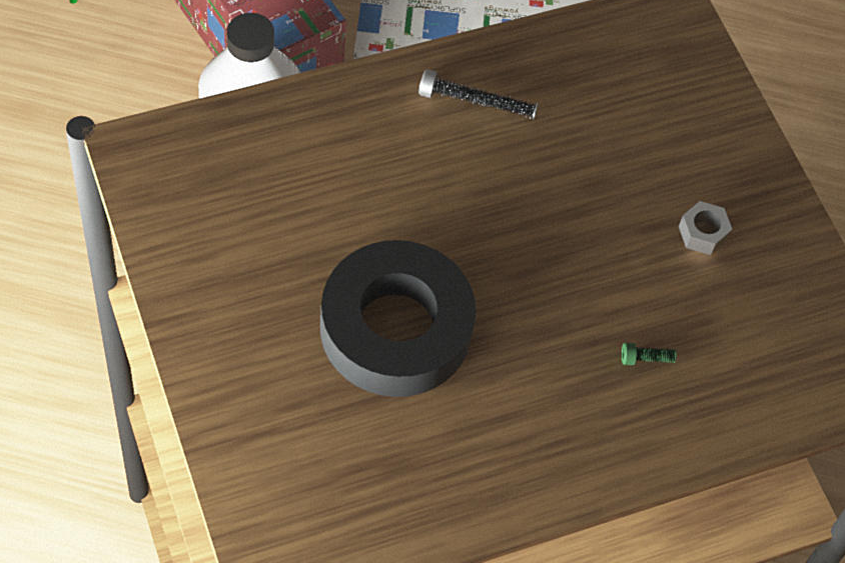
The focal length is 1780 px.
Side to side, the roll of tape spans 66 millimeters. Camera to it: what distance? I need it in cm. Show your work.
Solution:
True size = 6.6 cm (given)
Endpoints: (320, 318), (475, 318)
Size in pixels = 475 - 320 = 155 px
Distance from the camera = focal length * true size / size in pixels = 1780 * 6.6 / 155 = 75.8 cm
